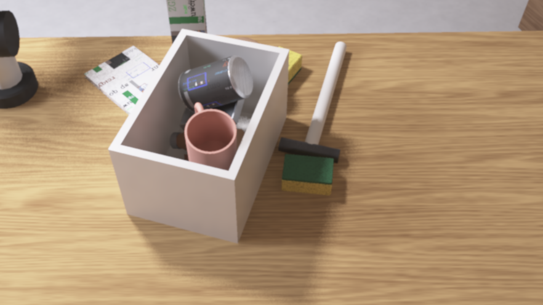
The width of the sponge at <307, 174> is 84 mm.
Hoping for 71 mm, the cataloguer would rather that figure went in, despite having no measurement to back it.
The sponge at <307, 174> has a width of 84 mm.
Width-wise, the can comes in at 70 mm.
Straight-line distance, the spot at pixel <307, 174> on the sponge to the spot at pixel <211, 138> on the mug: 178 mm.
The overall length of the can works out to 125 mm.
